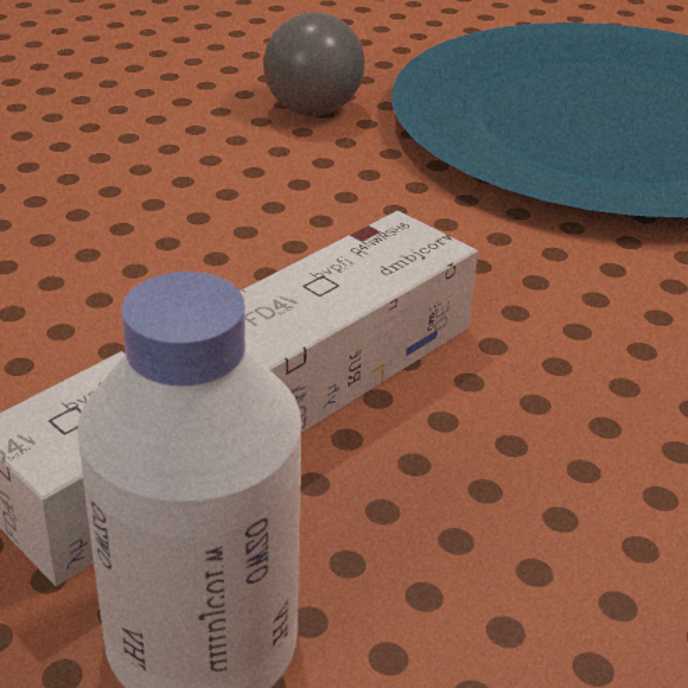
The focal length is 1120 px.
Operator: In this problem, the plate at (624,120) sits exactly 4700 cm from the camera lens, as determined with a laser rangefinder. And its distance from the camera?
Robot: I think there's been a mix-up: it looks like 62.6 cm, not 4700 cm.
